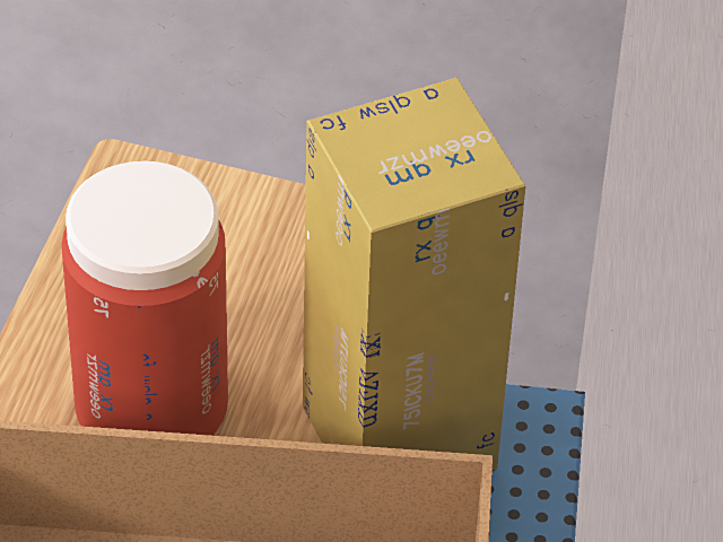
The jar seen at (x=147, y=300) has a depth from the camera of 122.6 cm.
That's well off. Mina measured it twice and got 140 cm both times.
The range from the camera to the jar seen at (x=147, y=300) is 140 cm.
